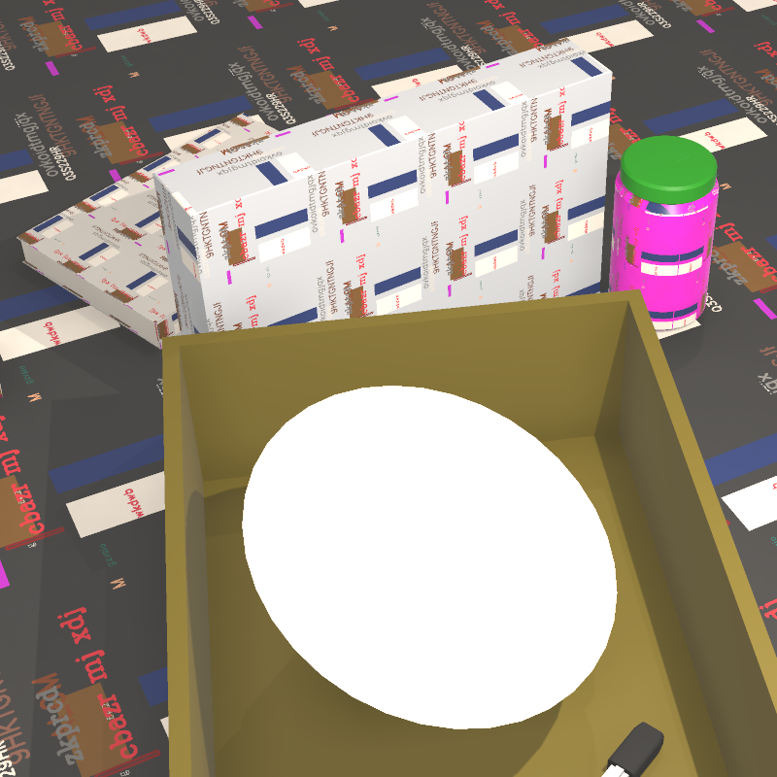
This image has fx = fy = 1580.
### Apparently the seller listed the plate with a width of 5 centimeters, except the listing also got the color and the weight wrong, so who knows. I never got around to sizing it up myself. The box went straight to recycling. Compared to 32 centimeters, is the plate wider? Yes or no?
no

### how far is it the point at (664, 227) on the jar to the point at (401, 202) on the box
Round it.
I get 19 centimeters.

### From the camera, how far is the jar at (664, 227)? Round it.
110 centimeters or so.

